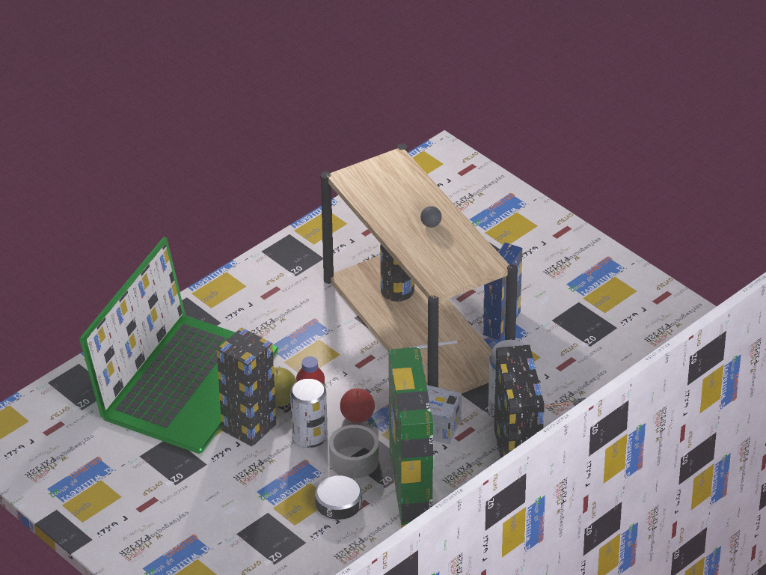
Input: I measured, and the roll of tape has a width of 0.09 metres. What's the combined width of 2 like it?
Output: 0.18 metres
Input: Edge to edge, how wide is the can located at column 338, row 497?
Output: 0.08 metres
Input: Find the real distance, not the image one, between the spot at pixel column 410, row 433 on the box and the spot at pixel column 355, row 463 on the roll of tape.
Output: 0.26 metres
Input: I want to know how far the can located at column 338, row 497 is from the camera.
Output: 5.26 metres
